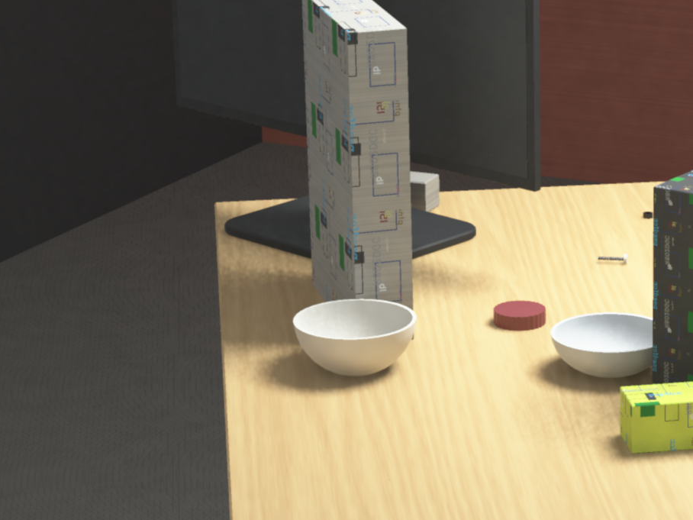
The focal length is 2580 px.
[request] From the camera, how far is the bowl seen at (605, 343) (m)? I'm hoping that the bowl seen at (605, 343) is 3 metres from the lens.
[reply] 2.24
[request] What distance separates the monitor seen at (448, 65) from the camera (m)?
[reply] 2.44
